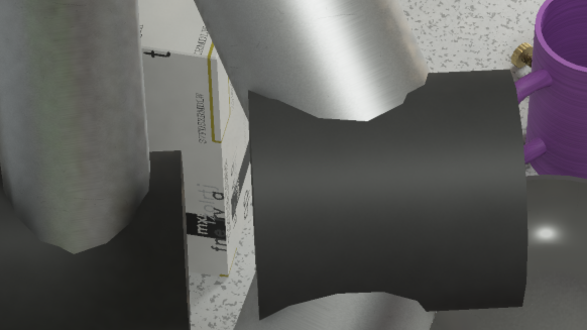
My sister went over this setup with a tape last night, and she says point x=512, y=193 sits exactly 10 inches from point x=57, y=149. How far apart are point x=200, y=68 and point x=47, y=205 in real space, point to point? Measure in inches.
6 inches

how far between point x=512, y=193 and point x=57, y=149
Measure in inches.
10 inches

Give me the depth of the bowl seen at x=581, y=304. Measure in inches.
48 inches

